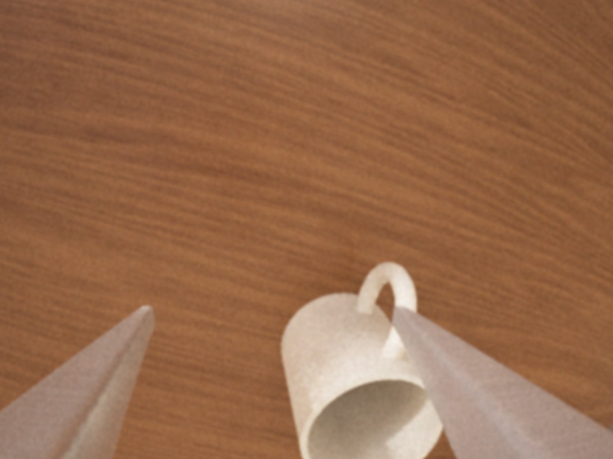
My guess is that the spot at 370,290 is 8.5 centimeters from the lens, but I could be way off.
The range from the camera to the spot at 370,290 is 25.3 centimeters.
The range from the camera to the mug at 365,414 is 26.6 centimeters.
